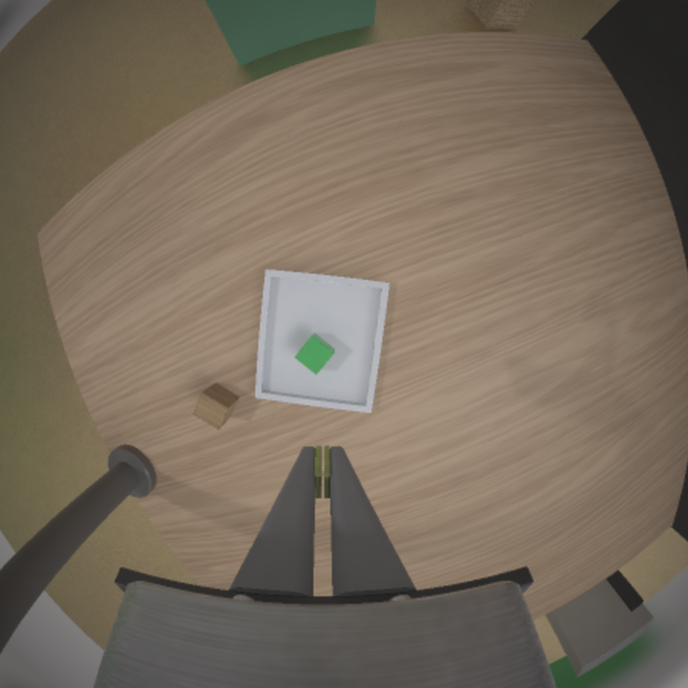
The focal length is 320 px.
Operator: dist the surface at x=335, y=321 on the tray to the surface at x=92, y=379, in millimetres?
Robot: 389 mm
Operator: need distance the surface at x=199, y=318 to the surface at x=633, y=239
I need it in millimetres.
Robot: 660 mm
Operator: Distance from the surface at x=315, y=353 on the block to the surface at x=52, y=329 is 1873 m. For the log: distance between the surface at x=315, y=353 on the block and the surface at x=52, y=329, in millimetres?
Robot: 1873 m can't be right. It looks like about 1873 mm.
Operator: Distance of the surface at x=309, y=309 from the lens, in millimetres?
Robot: 365 mm
